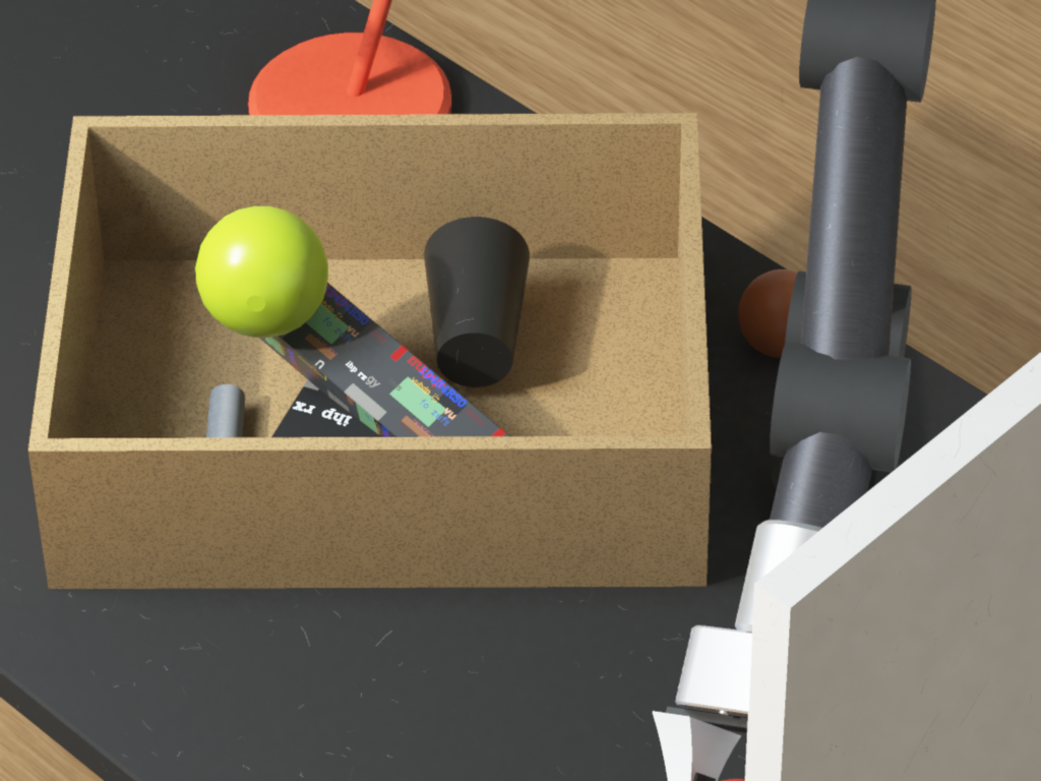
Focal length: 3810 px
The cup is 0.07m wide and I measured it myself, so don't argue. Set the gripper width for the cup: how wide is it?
0.07m
